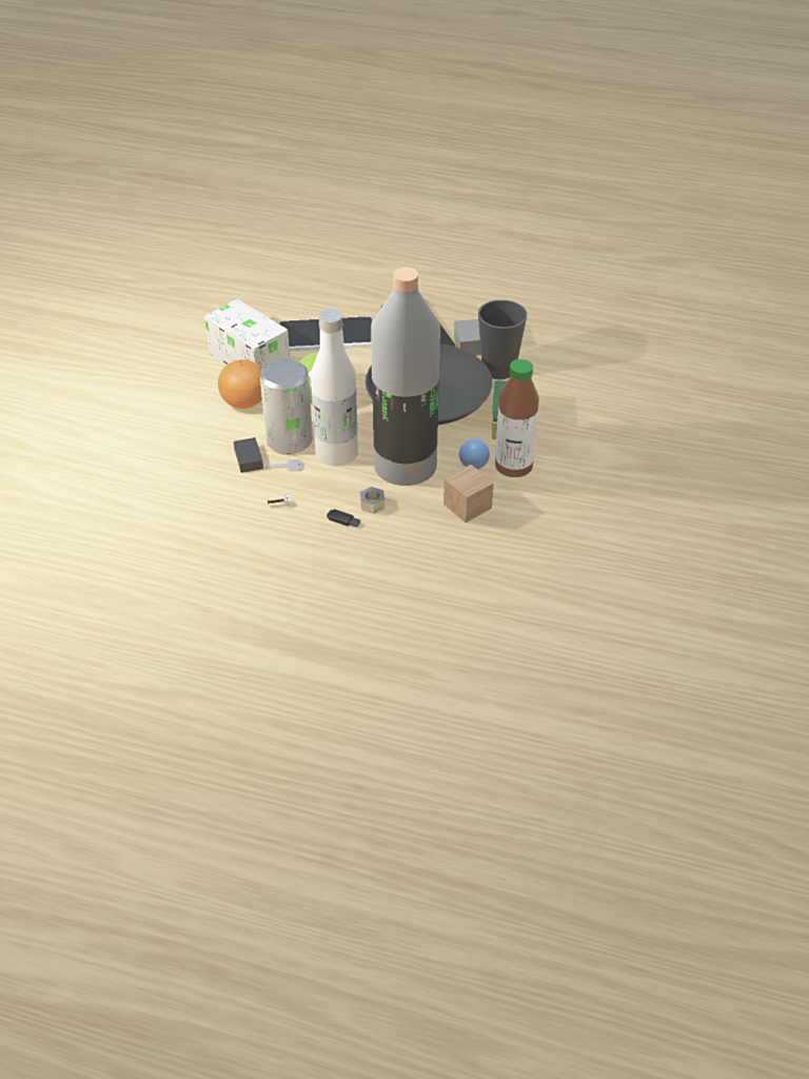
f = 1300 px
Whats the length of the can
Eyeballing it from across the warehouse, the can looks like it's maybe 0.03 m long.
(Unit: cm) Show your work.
Distance from the camera ~ 180.3 cm
Edges: (283, 359), (289, 453)
Apparent size = sqrt((289 - 283)**2 + (453 - 359)**2) = 94 px
Physical size = distance from the camera * apparent size / focal length = 180.3 * 94 / 1300 = 13.0 cm
